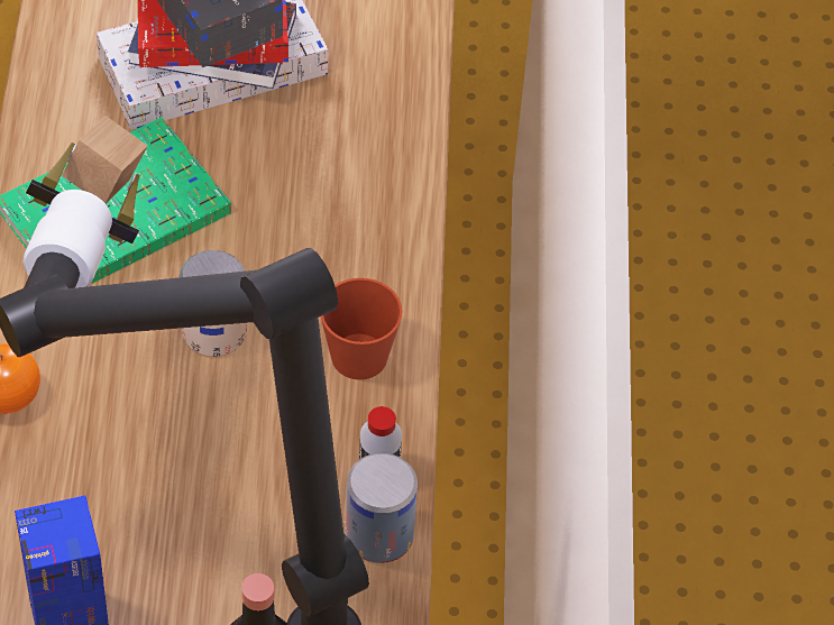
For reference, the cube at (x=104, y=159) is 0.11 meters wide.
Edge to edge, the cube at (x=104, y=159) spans 0.11 meters.
